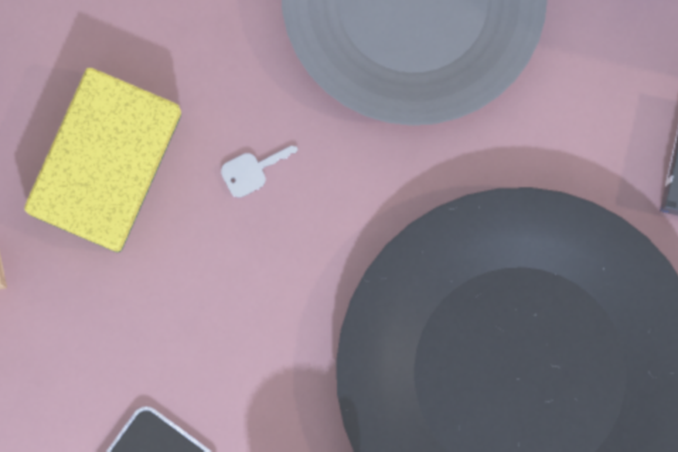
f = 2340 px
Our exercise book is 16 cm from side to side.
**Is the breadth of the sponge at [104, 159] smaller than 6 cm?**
No.

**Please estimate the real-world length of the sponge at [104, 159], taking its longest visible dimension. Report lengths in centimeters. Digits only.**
11

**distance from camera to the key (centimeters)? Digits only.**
163

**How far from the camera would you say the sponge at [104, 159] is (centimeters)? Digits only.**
161

